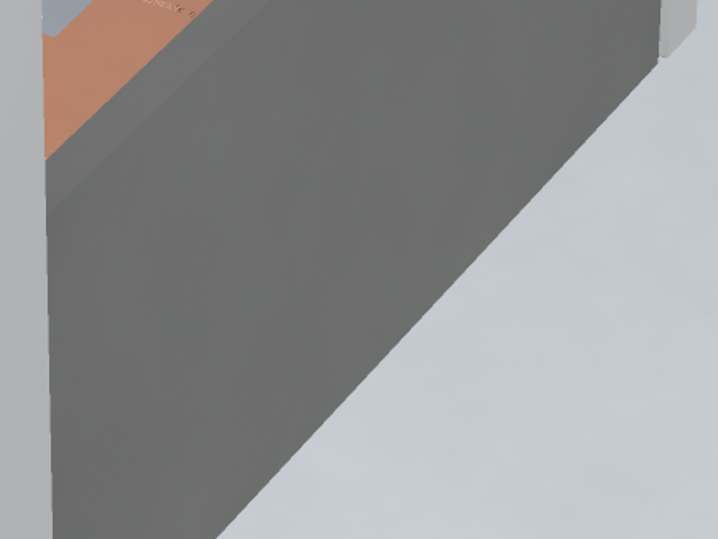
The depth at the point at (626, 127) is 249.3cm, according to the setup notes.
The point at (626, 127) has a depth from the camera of 249.3cm.
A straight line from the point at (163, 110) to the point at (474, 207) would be 10.8cm long.
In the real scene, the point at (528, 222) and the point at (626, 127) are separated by 7.8cm, point to point.
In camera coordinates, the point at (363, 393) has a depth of 234.9cm.
